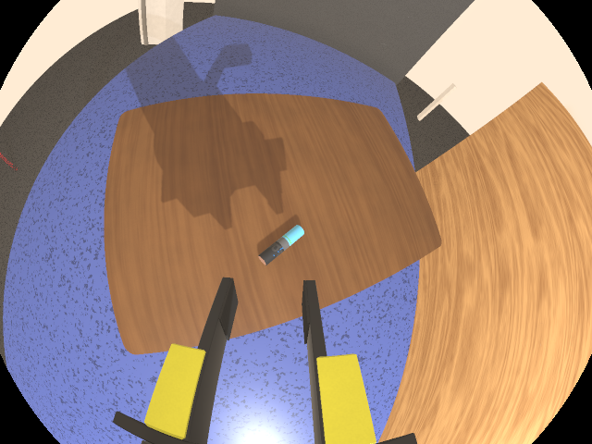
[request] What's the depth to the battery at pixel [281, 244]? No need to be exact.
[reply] Around 16 centimetres.
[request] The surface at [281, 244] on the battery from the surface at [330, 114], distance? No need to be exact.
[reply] Around 20 centimetres.
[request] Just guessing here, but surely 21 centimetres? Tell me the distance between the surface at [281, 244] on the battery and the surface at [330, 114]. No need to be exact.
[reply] Around 20 centimetres.
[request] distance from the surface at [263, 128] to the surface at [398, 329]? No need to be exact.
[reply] Around 27 centimetres.
